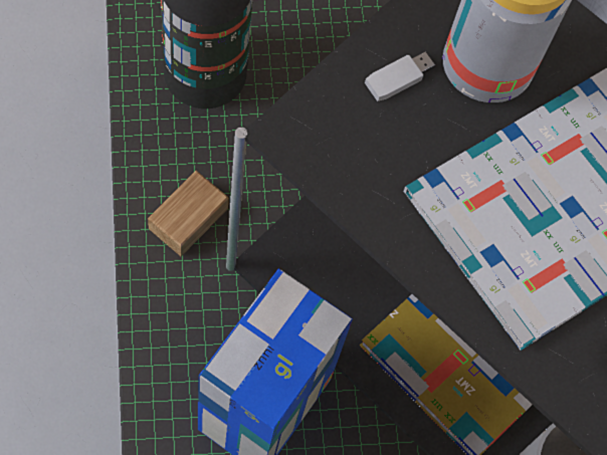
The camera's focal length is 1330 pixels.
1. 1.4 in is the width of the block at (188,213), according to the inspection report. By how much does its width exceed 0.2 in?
It works out to 1.2 in.
